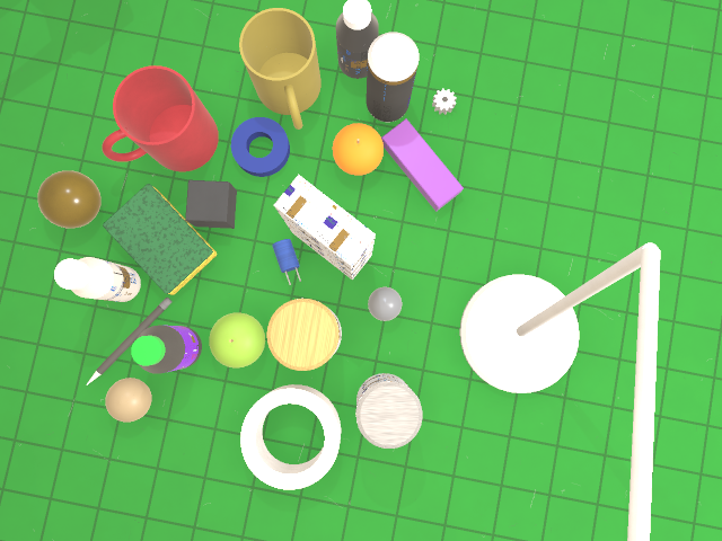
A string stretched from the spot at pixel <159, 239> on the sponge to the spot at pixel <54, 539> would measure 37 cm.
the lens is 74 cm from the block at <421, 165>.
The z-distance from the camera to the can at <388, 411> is 62 cm.
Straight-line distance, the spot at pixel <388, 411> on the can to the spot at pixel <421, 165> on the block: 30 cm.
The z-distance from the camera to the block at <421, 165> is 74 cm.
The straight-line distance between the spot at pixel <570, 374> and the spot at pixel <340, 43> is 47 cm.
